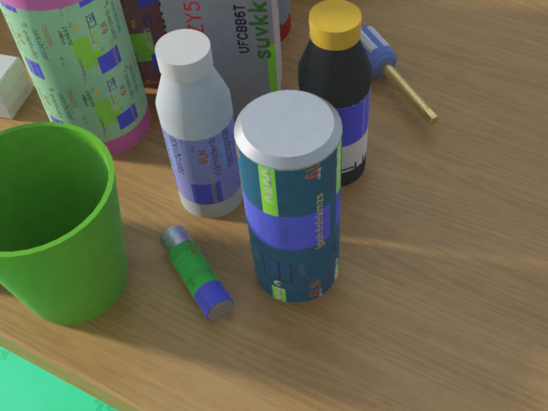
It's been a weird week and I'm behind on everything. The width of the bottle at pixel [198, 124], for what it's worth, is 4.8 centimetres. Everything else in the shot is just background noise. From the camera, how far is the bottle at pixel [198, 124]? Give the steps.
Real span = 4.8 cm (given)
Opposite edges: (163, 132), (233, 114)
Span in pixels = sqrt((233 - 163)^2 + (132 - 114)^2) = 72 px
Focal length ≈ 710 px
Distance = focal length * real span / span in pixels = 710 * 4.8 / 72 = 47.3 cm
